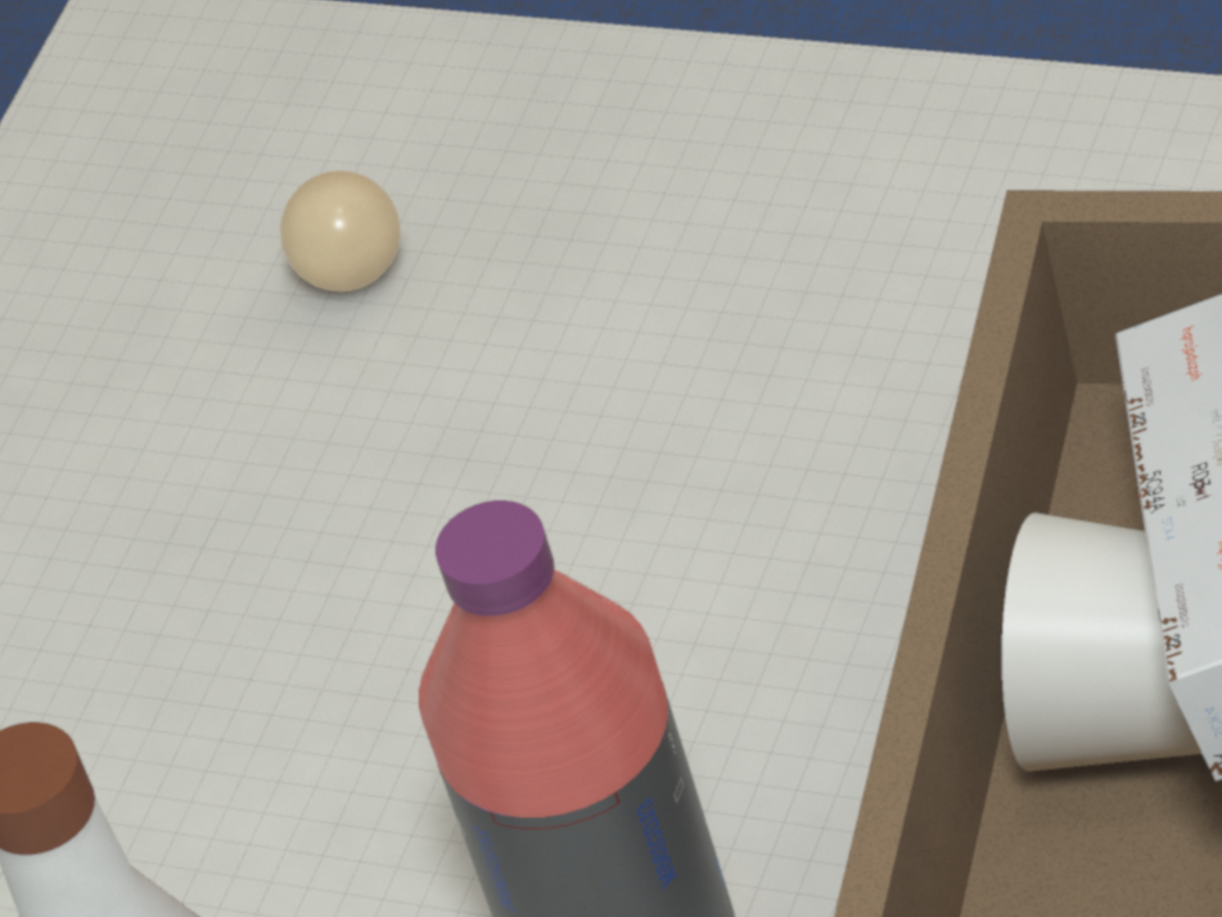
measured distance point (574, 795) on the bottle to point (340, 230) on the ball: 0.35 m
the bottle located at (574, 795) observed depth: 1.51 m
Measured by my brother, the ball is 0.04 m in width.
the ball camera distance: 1.85 m
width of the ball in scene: 0.04 m
